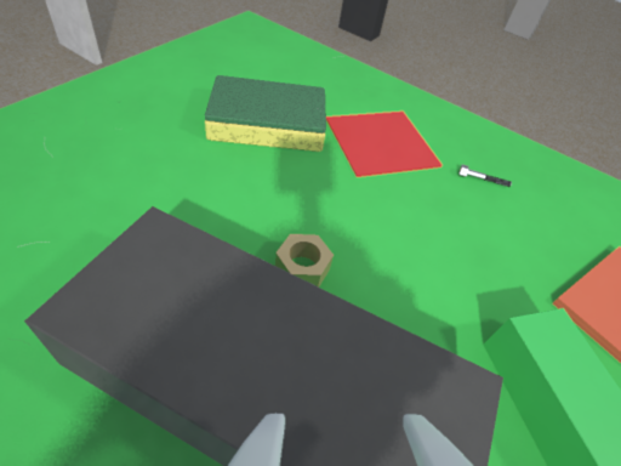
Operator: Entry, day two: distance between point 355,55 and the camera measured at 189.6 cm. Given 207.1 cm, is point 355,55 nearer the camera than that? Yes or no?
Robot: yes
